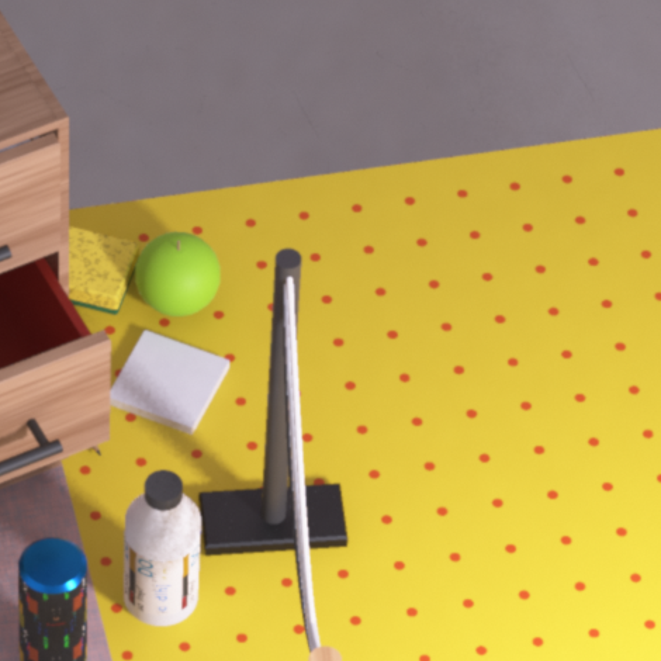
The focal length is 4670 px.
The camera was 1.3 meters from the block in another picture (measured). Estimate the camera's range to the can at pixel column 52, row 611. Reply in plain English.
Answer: Around 3.58 meters.
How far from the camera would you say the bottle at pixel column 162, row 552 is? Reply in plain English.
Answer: The camera is 3.62 meters from the bottle at pixel column 162, row 552.
